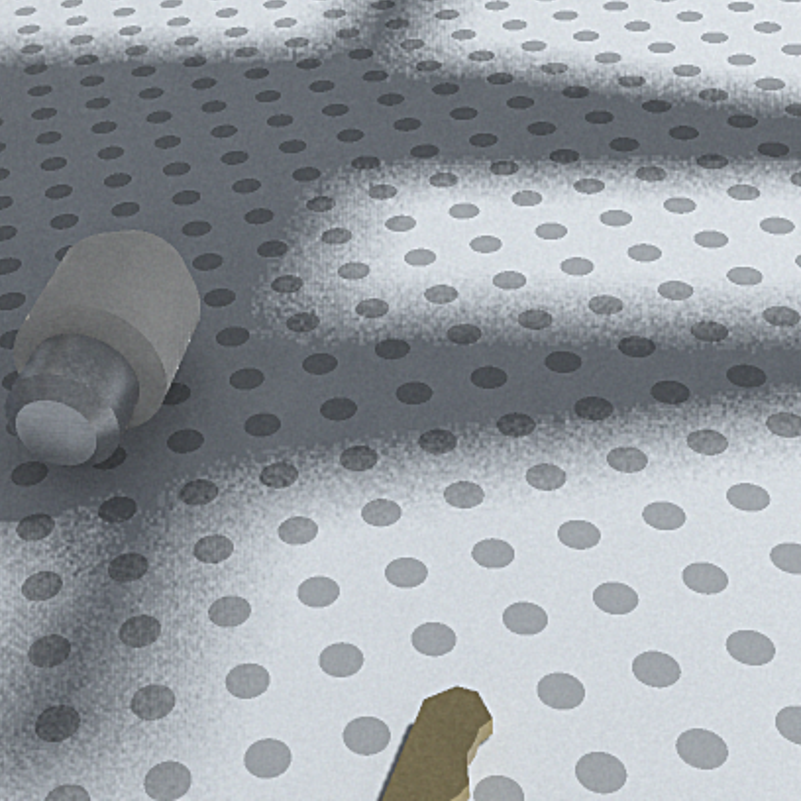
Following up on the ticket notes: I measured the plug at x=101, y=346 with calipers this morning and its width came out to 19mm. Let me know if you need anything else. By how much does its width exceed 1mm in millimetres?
18mm
